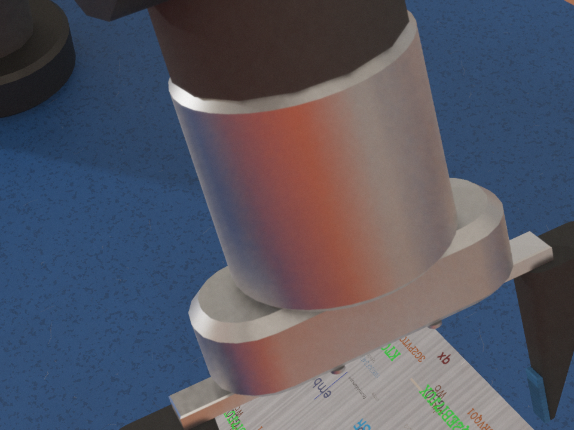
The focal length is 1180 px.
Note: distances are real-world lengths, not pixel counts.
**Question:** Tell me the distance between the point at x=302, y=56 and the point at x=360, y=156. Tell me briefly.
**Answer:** Around 3.2 cm.

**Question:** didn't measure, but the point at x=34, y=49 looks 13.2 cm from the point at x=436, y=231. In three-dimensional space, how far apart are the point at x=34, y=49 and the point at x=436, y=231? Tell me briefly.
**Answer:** Roughly 54.9 cm in a straight line.

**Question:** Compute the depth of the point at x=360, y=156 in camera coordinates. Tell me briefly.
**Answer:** 31.2 cm.

